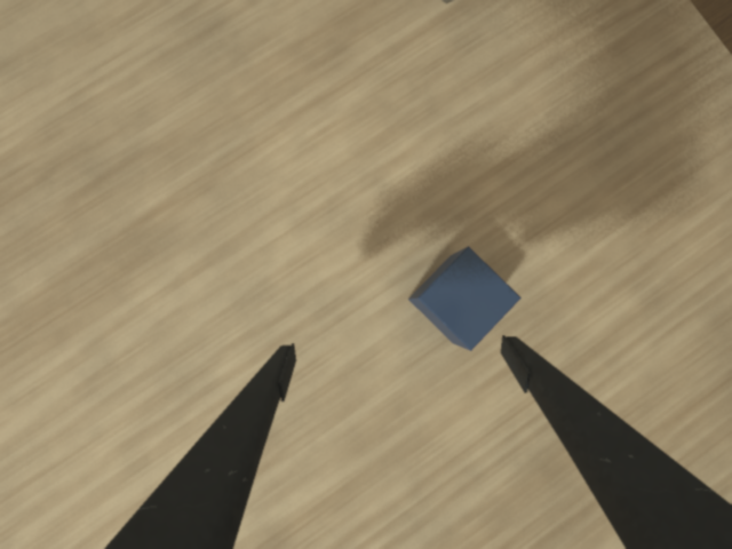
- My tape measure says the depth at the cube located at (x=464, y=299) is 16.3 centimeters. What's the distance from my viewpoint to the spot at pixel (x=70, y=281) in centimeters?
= 19.1
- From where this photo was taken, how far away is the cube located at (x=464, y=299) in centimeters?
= 16.3
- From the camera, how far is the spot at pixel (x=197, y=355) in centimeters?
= 19
